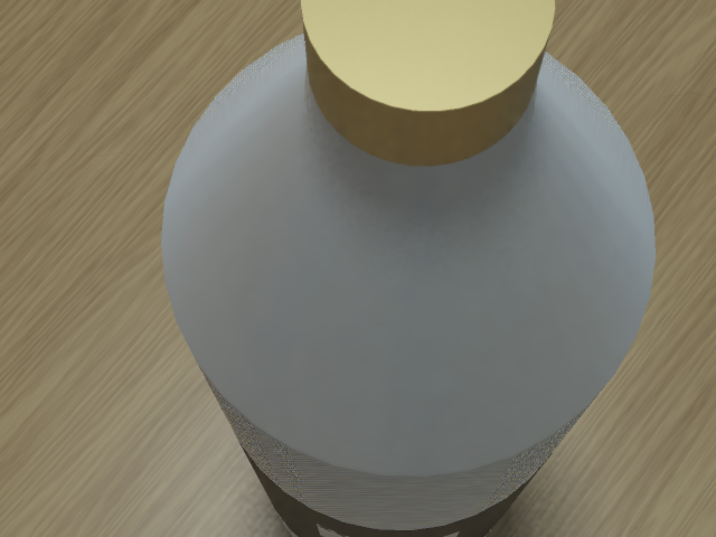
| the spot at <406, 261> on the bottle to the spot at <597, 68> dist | 33.8 cm |
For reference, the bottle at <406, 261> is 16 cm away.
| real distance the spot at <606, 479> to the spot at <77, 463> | 17.5 cm |
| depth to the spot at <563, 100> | 17 cm |
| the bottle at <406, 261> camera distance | 16 cm |
